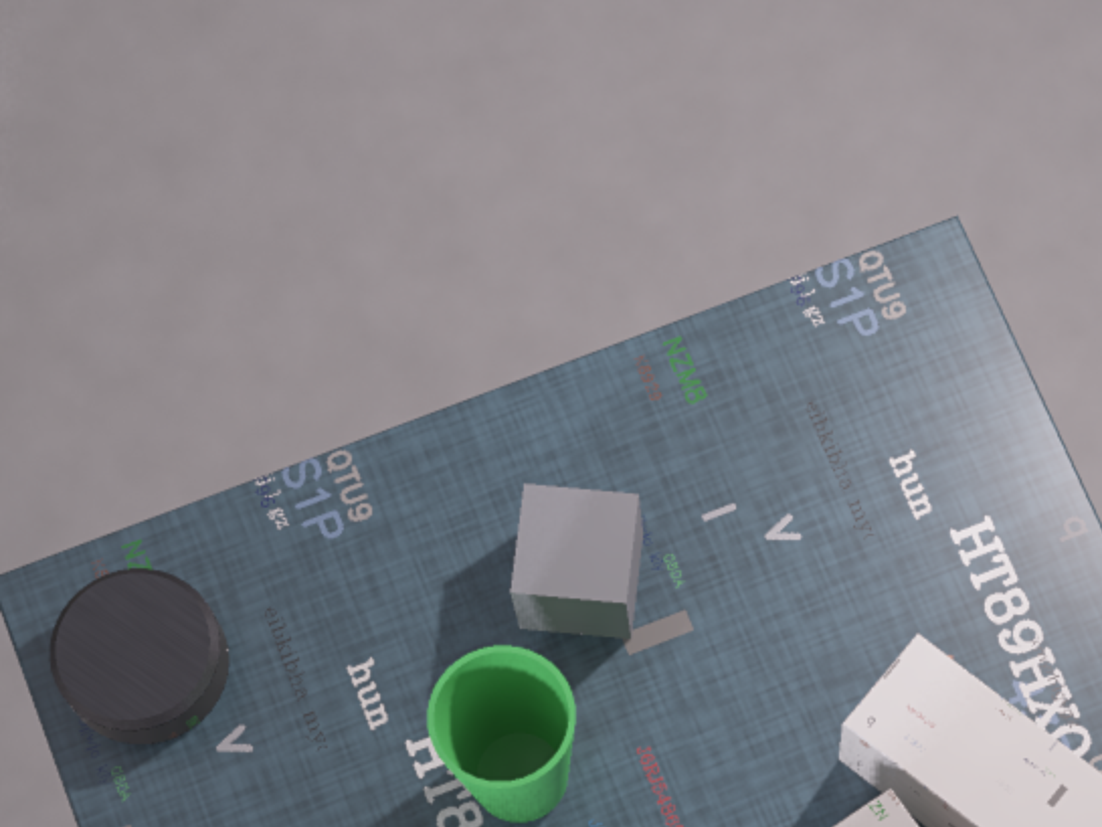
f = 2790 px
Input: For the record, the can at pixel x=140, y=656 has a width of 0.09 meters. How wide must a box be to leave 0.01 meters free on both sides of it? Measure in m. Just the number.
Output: 0.11
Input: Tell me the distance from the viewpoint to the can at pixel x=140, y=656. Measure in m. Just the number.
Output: 1.5
